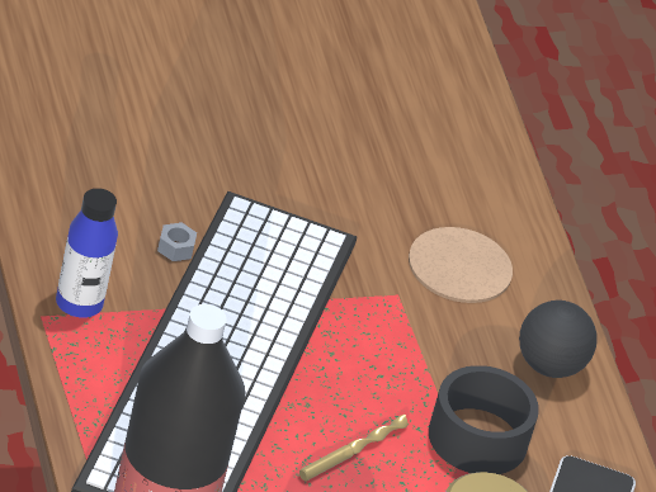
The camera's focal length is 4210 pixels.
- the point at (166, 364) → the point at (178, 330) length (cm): 39
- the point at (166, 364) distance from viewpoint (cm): 341
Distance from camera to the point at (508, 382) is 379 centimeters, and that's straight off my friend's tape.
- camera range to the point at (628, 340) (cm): 510
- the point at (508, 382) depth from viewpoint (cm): 379
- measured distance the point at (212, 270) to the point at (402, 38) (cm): 44
